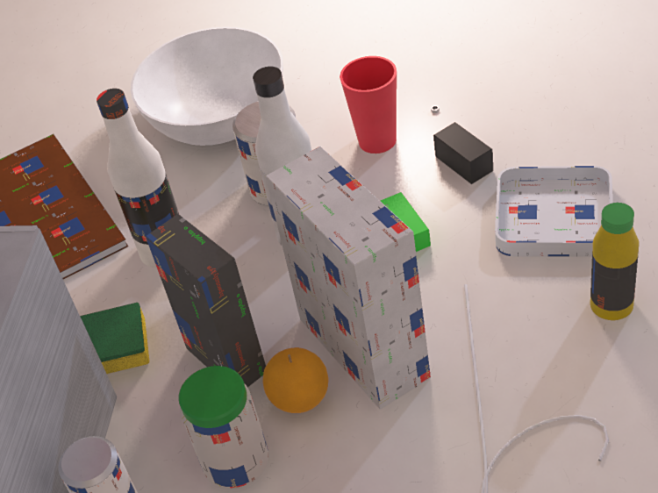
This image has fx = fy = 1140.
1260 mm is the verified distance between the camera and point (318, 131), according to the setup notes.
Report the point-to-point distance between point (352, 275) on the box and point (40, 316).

246 mm

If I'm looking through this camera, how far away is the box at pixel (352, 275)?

872 mm

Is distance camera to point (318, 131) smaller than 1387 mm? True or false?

true

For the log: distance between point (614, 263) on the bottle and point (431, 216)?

227 mm

